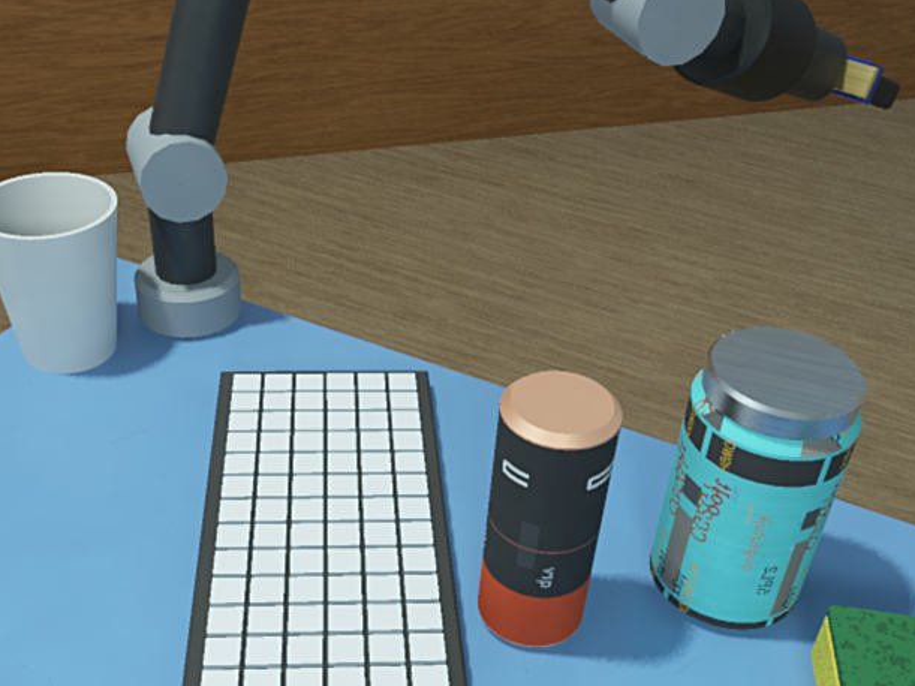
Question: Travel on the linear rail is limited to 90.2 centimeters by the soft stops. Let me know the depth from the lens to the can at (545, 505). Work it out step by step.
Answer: Physical size: about 5.1 cm
Edge pixels: (490, 498), (601, 520)
Apparent size = sqrt((601 - 490)^2 + (520 - 498)^2) = 113 px
Focal length: about 1110 px
Distance from the camera = focal length * physical size / apparent size = 1110 * 5.1 / 113 = 50.1 cm
